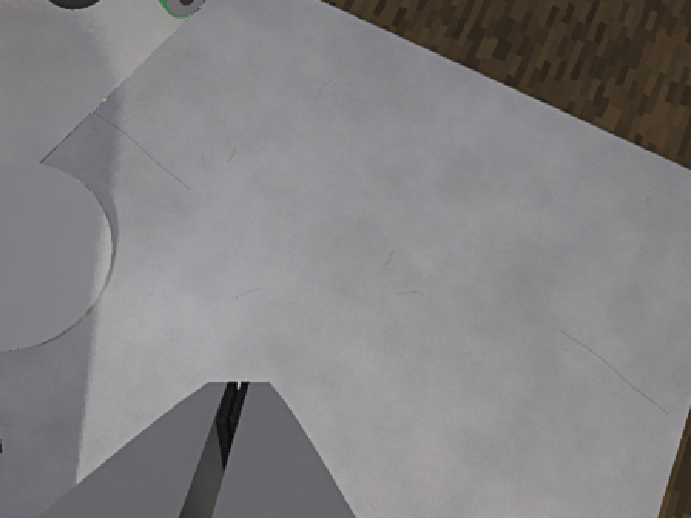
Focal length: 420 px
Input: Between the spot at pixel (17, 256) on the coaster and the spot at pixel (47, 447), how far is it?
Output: 9.1 centimeters
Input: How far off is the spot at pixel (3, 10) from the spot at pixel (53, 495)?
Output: 24.8 centimeters
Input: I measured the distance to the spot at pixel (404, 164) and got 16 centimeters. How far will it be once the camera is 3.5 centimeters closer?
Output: 12.5 centimeters
